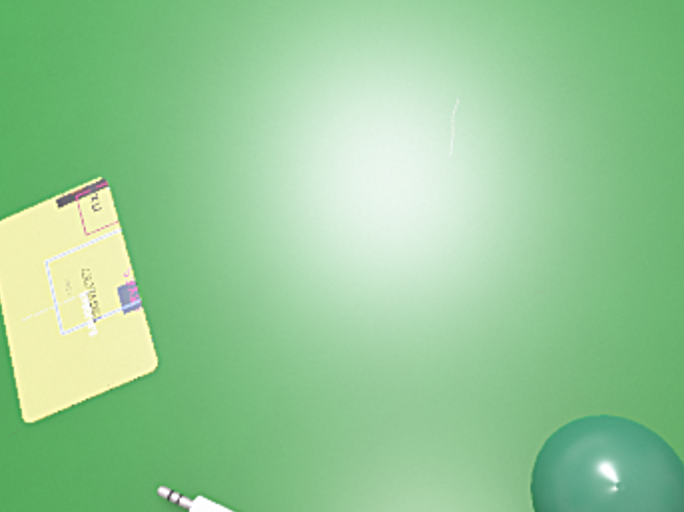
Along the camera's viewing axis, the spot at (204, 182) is 32.2cm out.
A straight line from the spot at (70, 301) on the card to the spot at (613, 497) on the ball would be 20.1cm long.
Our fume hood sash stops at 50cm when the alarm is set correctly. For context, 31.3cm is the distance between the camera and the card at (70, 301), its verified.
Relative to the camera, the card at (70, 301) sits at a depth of 31.3cm.
